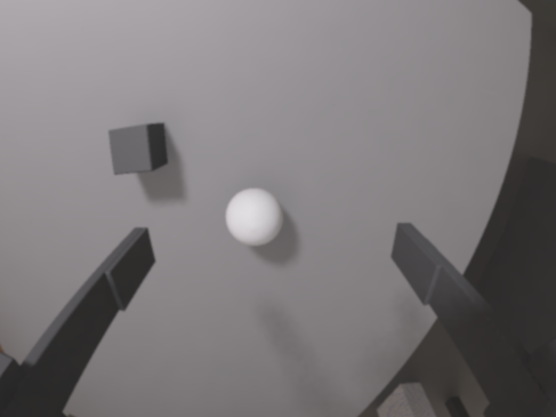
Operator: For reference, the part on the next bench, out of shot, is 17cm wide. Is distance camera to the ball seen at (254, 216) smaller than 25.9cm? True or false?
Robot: True
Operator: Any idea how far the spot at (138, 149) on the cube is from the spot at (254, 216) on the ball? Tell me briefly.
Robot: roughly 8.8cm
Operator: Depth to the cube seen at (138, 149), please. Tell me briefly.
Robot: That's 15.7cm.
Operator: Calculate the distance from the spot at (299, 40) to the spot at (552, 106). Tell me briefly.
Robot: It comes to 159.5cm.
